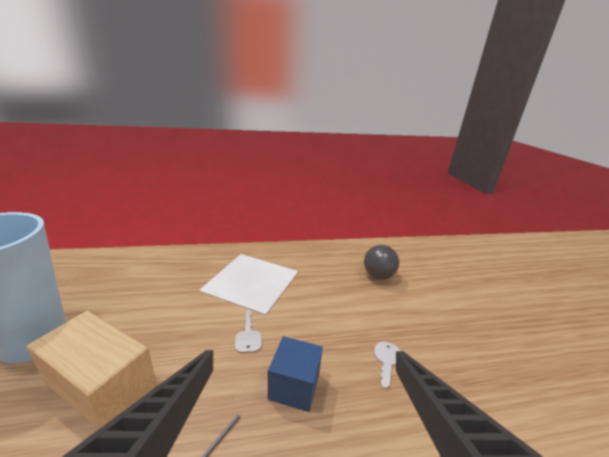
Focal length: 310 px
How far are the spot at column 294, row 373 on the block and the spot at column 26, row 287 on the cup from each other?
Straight line: 218mm.

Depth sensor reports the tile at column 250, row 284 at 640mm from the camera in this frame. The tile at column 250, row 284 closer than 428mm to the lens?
nope

